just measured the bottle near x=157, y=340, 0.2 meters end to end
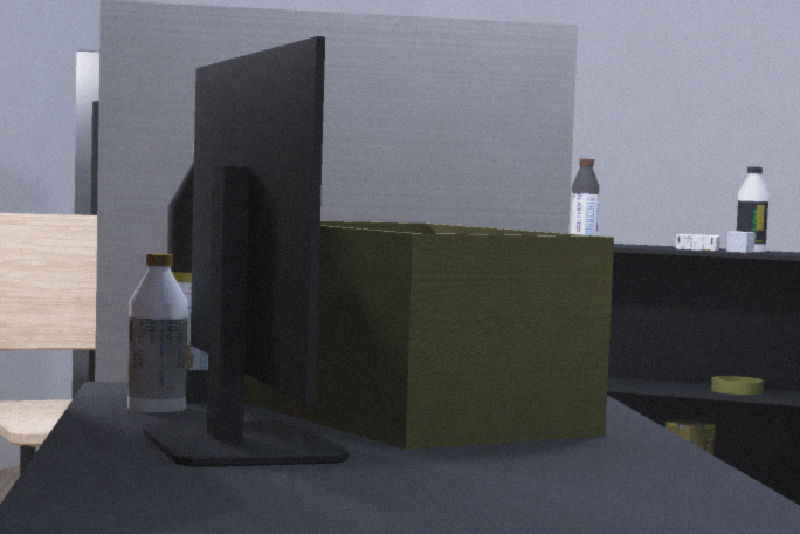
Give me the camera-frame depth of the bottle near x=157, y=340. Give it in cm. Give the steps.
Actual span = 20.0 cm (your figure)
Edges: (156, 411), (159, 253)
Span in pixels = √((159 - 156)² + (411 - 253)²) = 158 px
Focal length ≈ 1650 px
Depth = focal length · actual span / span in pixels = 1650 · 20.0 / 158 = 208.9 cm
